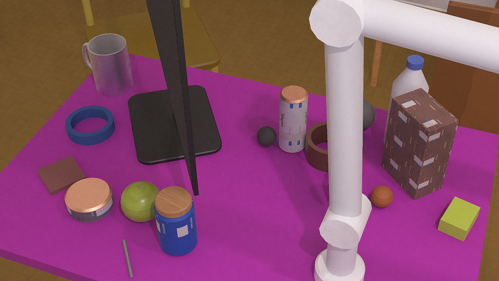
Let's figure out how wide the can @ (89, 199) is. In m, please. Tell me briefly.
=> 0.083 metres
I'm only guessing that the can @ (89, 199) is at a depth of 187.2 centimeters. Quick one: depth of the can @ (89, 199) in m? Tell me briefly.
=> 1.191 metres from the camera.
